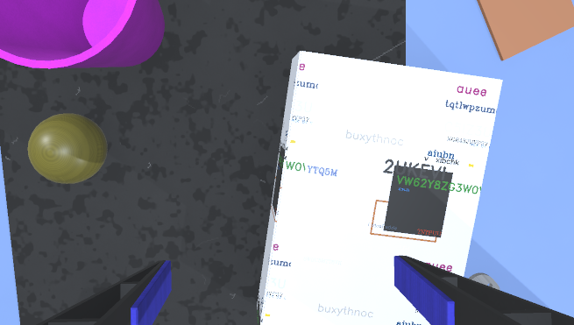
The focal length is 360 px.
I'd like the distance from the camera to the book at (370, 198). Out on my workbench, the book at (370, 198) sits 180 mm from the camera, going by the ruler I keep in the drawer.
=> That's 180 mm.
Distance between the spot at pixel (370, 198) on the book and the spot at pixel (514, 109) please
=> 105 mm
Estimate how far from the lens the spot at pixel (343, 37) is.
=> The camera is 195 mm from the spot at pixel (343, 37).
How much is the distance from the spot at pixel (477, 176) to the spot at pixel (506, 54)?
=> It comes to 75 mm.
